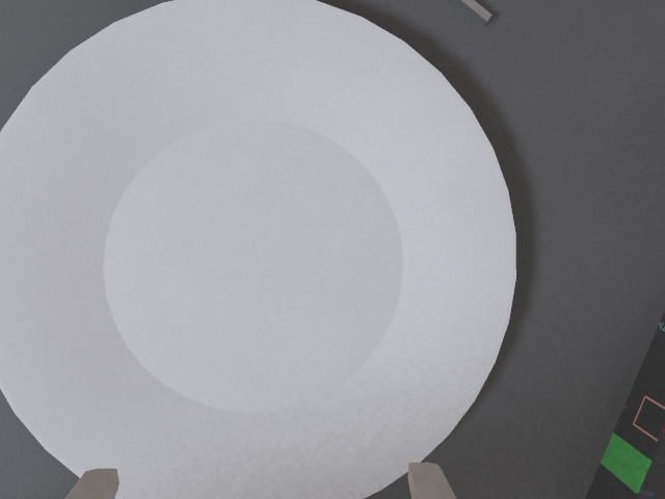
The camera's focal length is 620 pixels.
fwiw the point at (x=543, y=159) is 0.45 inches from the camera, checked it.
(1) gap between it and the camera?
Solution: About 13 inches, going by the photo. Is 0.45 inches a typo?
